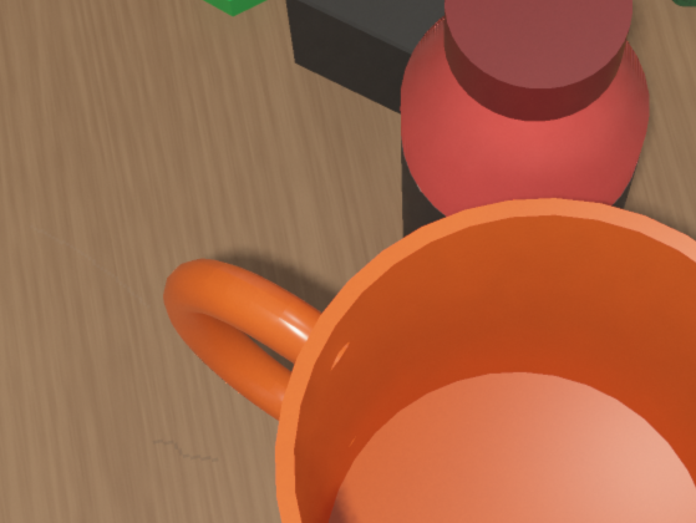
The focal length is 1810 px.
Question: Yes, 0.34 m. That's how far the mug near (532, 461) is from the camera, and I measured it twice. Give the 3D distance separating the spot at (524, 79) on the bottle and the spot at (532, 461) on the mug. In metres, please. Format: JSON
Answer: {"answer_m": 0.111}

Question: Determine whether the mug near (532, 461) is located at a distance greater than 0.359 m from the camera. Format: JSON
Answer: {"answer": false}

